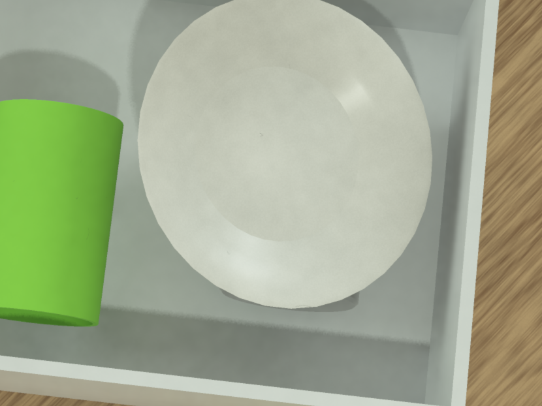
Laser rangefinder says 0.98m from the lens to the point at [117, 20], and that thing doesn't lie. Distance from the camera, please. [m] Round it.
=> Using the given value, 0.98m.
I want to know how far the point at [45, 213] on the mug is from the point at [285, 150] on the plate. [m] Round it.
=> Straight line: 0.13m.
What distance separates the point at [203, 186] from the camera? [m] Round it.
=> Depth: 0.84m.
